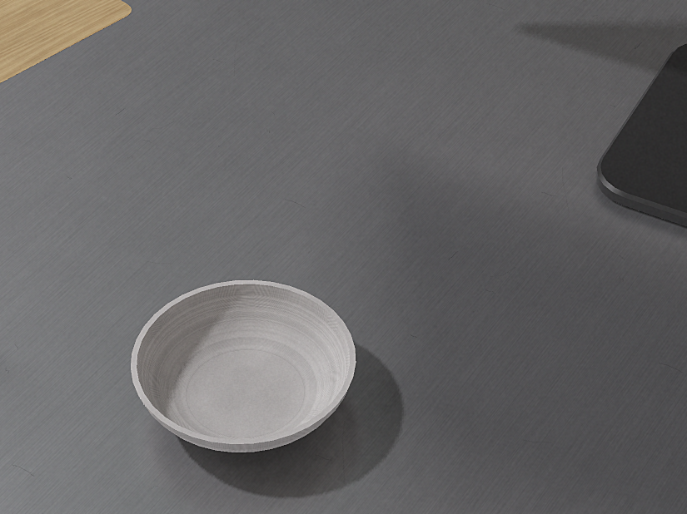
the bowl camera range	83 cm.
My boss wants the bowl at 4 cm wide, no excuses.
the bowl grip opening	11 cm.
